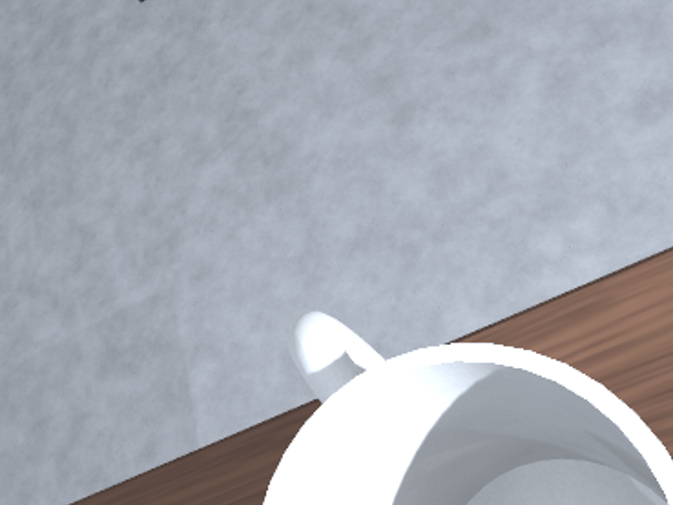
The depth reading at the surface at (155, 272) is 1.55 metres.
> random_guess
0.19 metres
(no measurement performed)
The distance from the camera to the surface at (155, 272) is 1.55 metres.
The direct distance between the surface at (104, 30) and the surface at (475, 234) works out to 1.11 metres.
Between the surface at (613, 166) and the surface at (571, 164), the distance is 0.06 metres.
